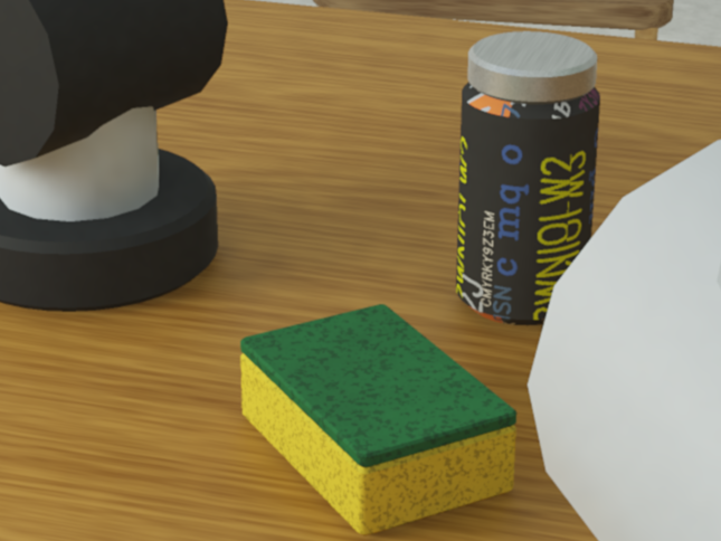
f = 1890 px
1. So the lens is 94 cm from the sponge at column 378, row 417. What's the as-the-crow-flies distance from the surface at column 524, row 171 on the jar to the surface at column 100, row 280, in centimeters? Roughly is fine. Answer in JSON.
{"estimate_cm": 26}
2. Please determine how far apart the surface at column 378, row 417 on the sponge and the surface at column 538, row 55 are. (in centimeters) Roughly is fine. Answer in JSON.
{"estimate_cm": 26}
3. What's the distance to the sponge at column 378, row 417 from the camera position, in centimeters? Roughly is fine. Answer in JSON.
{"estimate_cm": 94}
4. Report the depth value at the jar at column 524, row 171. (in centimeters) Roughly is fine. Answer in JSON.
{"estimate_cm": 108}
